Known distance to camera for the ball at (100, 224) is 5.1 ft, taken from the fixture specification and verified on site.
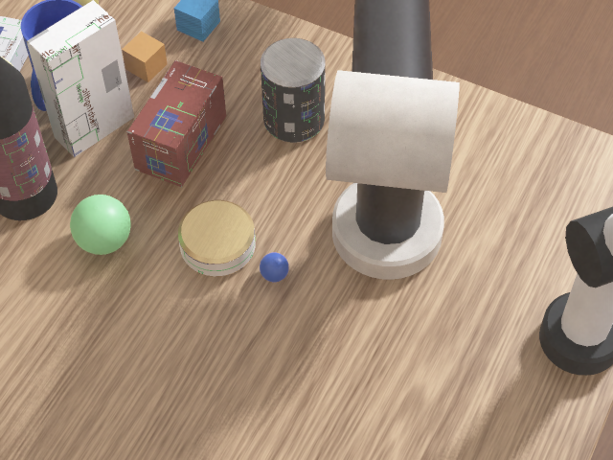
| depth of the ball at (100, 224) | 5.1 ft |
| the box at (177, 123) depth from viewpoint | 5.3 ft |
